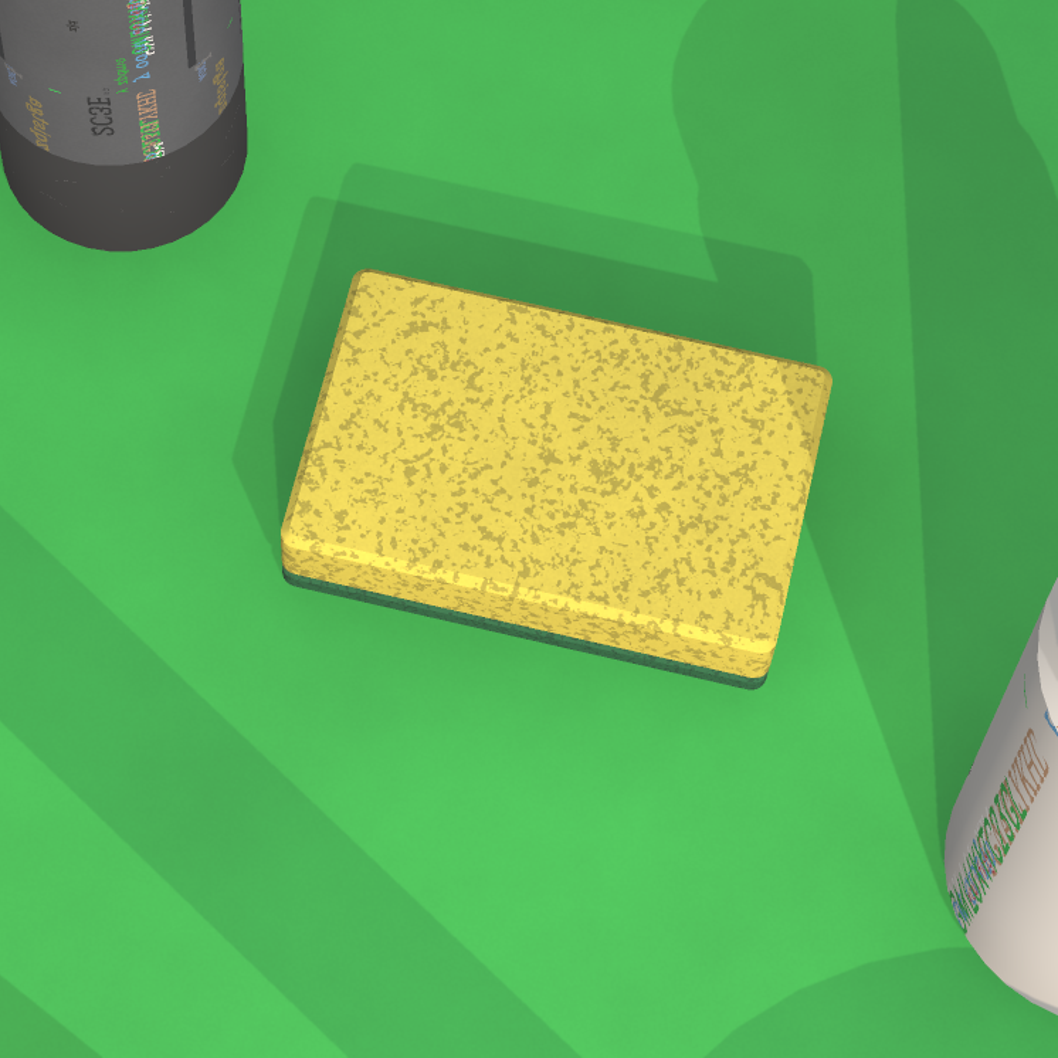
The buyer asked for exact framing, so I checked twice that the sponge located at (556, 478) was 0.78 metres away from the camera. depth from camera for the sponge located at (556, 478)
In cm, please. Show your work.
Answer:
Depth ≈ 78.0 cm (from the question)
Answer: 78.0 cm
